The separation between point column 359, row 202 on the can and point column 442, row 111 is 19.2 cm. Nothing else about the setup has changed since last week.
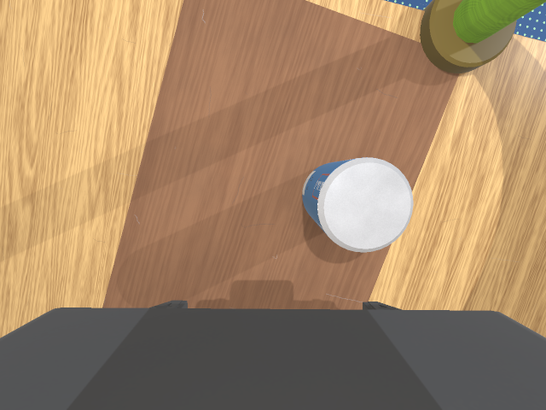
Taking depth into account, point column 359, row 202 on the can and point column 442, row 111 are 19.2 cm apart.
